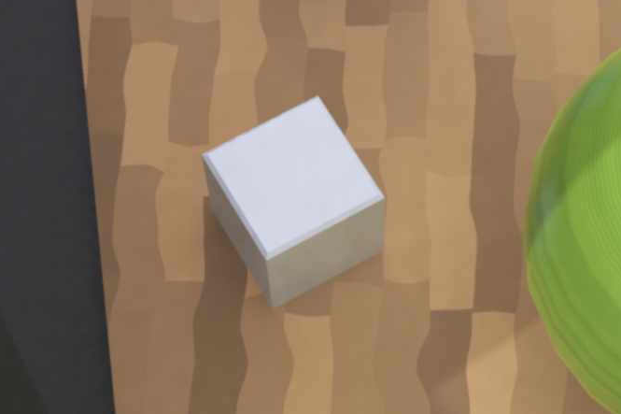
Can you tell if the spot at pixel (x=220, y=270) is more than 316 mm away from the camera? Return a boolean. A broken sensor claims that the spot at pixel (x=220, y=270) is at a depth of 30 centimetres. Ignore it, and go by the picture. true
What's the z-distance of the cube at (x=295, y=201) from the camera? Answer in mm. approx. 350 mm
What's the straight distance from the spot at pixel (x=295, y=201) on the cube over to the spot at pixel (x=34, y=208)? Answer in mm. approx. 86 mm
